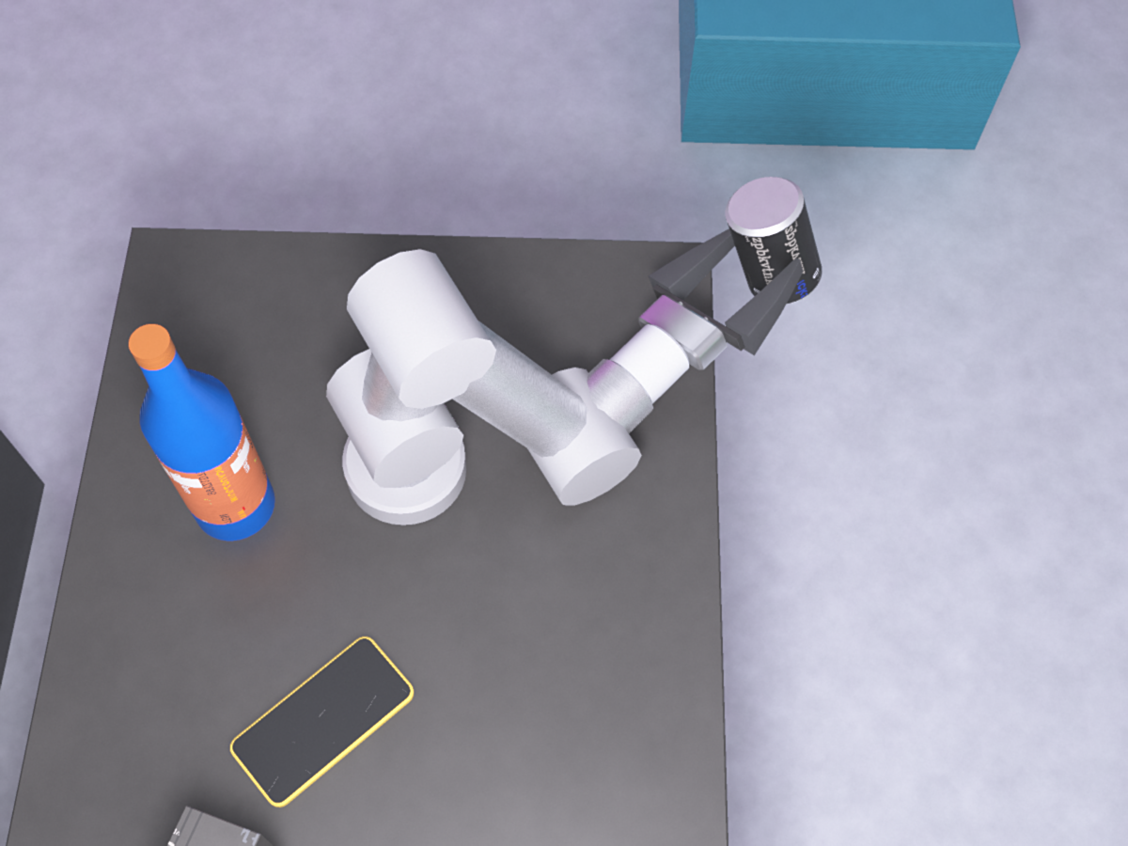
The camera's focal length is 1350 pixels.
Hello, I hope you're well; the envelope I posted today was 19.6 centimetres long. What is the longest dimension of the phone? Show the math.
Depth: about 116.6 cm
Edges: (251, 778), (393, 664)
Span in pixels = sqrt((393 - 251)^2 + (778 - 664)^2) = 182 px
Real span = depth * span in pixels / focal length = 116.6 * 182 / 1350 = 15.7 cm
